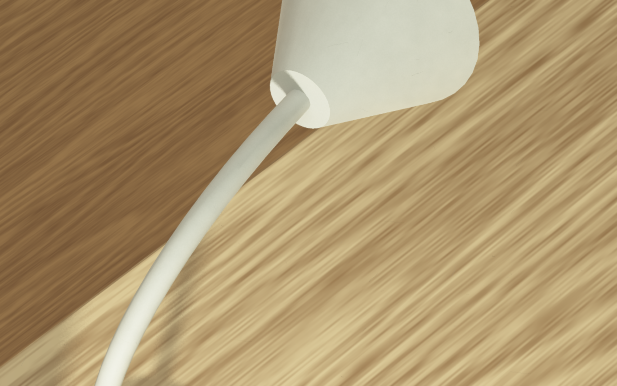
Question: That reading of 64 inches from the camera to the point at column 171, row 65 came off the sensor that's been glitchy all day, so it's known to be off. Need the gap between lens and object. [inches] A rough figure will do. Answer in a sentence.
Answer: The point at column 171, row 65 sits about 73 inches away.

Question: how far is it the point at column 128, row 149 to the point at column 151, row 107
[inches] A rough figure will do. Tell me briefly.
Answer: Just about 3 inches.

